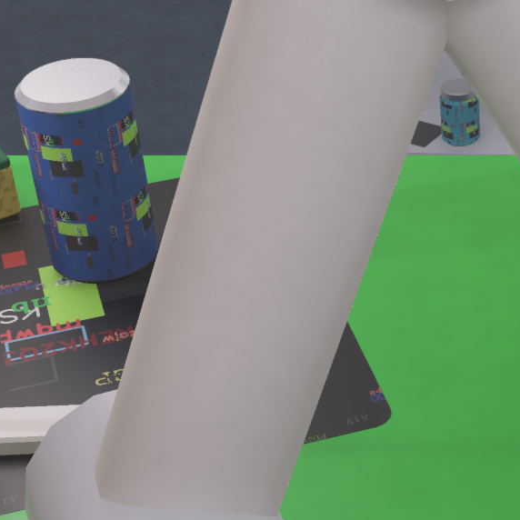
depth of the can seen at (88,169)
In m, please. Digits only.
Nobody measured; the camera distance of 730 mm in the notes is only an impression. 0.968
